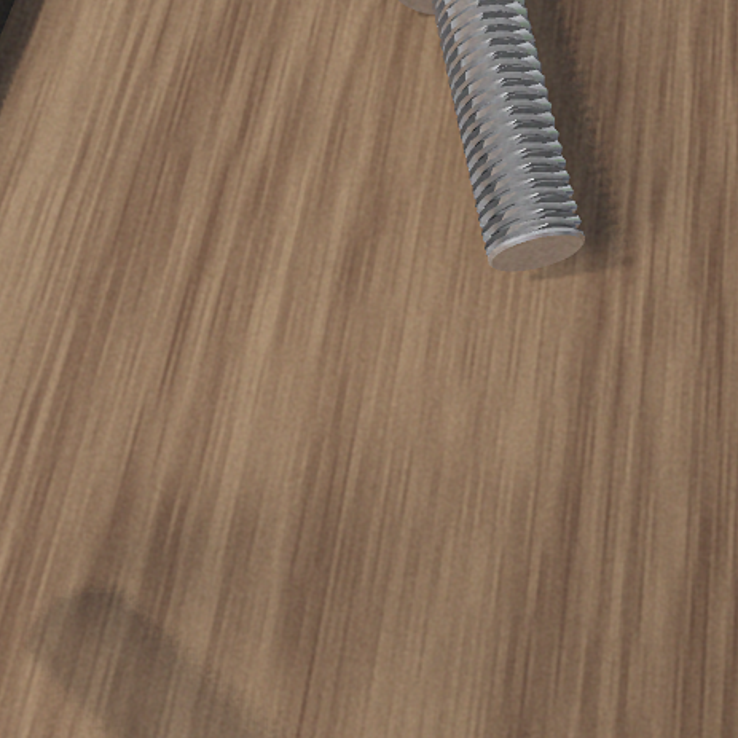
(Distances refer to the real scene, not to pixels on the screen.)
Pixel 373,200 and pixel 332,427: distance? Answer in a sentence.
As the crow flies, pixel 373,200 to pixel 332,427 is 0.042 m.
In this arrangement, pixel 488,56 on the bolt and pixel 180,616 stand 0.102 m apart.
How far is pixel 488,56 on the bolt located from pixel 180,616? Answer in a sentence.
The 3D distance between pixel 488,56 on the bolt and pixel 180,616 comes to 0.102 m.
